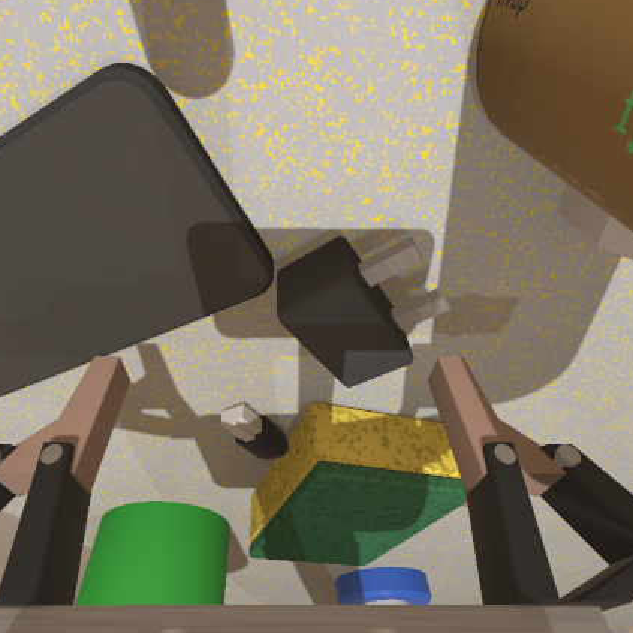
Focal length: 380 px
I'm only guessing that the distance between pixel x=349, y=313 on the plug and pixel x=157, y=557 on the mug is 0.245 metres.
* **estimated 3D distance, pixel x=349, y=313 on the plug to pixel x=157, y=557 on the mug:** 0.209 metres
